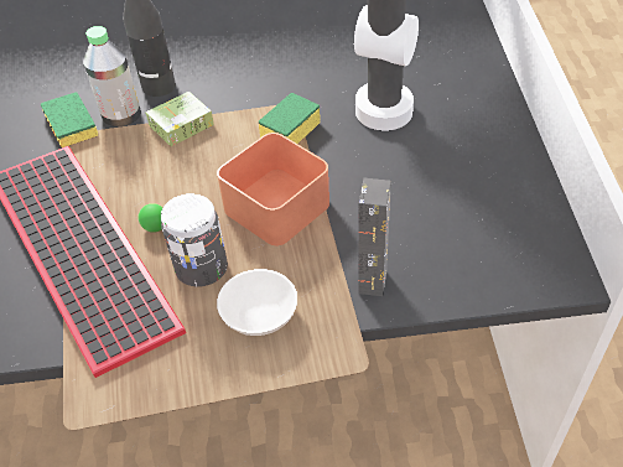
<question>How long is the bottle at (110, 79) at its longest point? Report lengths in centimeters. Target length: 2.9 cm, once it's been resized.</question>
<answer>16.4</answer>
